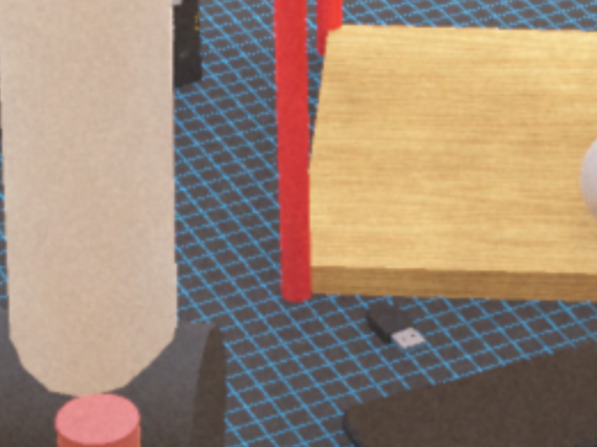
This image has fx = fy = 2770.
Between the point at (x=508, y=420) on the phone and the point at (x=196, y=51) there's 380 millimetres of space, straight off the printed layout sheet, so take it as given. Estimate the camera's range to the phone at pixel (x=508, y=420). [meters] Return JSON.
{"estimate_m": 1.356}
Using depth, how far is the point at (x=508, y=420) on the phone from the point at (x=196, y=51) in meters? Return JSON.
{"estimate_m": 0.38}
